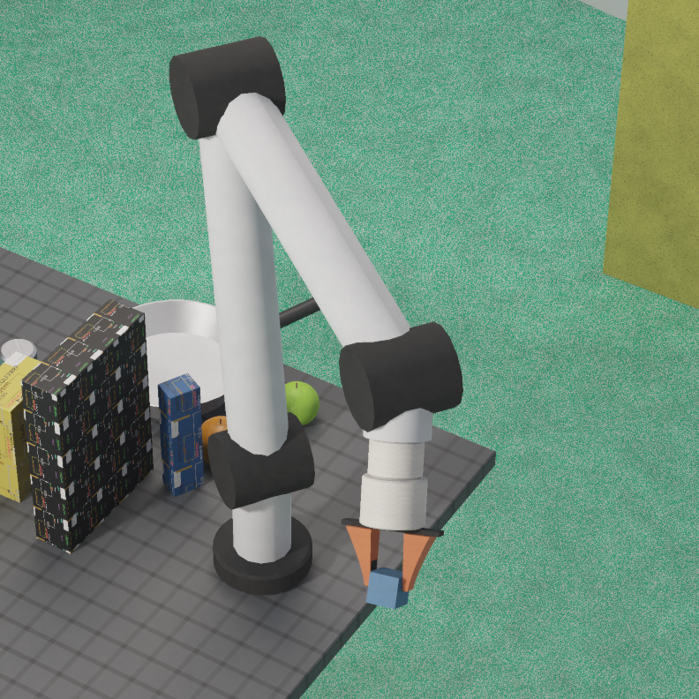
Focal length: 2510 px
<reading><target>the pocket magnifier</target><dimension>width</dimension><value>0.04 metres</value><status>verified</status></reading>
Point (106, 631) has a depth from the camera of 3.27 metres.
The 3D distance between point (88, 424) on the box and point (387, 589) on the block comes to 0.6 metres.
